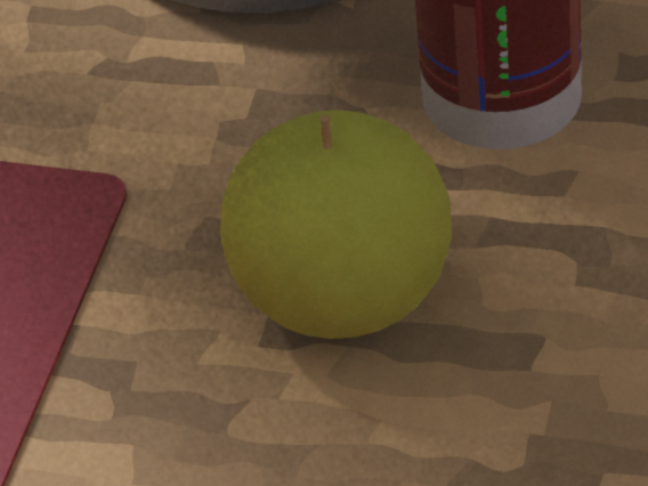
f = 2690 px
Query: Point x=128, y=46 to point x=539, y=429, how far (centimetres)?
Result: Approx. 20.7 cm.
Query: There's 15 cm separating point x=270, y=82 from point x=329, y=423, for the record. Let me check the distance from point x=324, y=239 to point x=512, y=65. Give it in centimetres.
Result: Approx. 10.6 cm.
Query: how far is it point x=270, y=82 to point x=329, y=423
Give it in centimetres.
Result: 15 cm.
